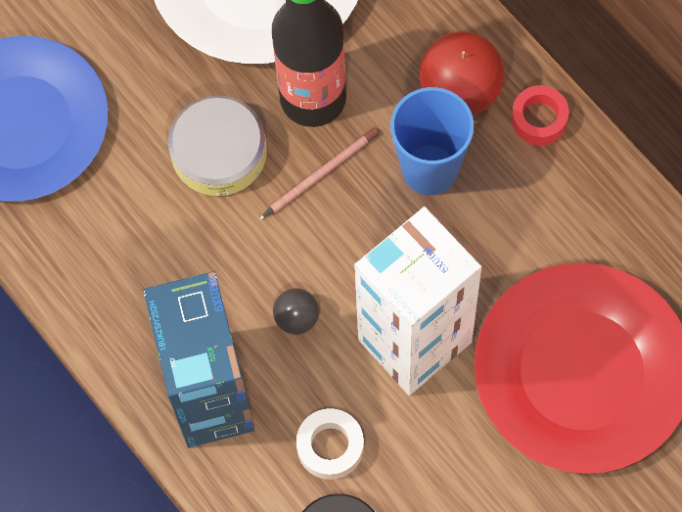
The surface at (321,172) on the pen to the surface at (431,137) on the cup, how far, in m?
around 0.1 m
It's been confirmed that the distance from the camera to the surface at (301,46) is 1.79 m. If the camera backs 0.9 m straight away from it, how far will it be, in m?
2.69 m
